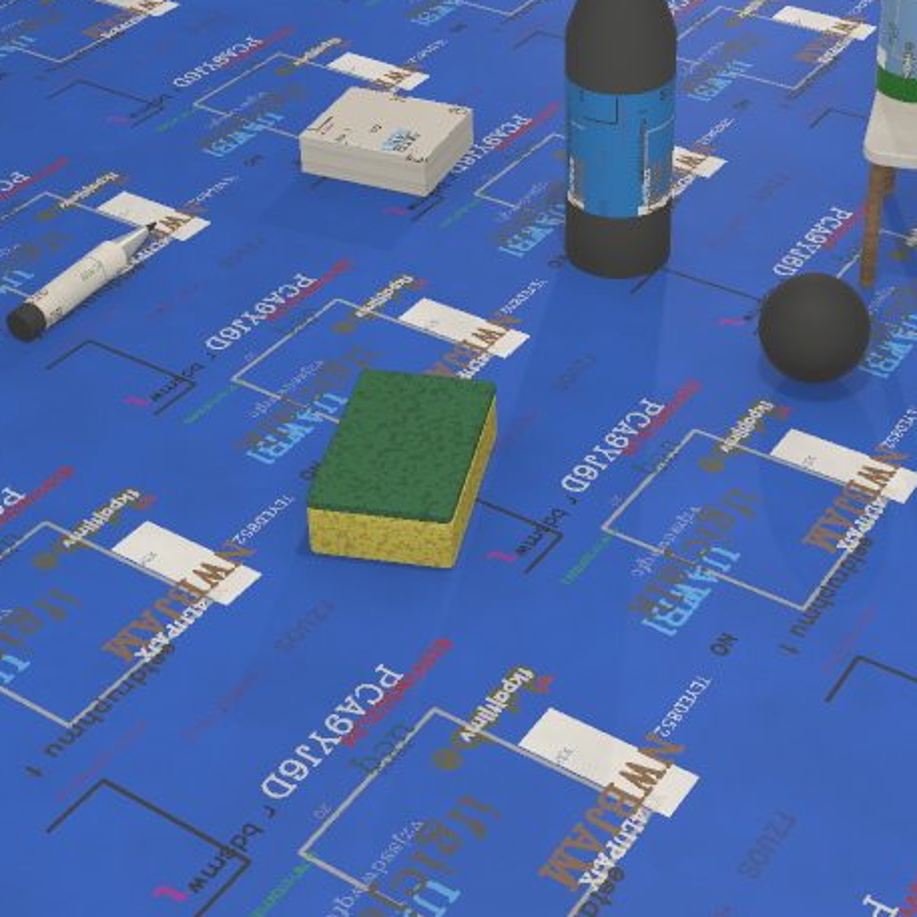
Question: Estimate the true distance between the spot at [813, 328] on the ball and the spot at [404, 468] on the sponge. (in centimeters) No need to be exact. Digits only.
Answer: 22

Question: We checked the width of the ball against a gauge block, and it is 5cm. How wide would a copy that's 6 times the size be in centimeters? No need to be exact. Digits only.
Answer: 30

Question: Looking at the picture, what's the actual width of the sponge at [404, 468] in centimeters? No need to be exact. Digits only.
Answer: 7

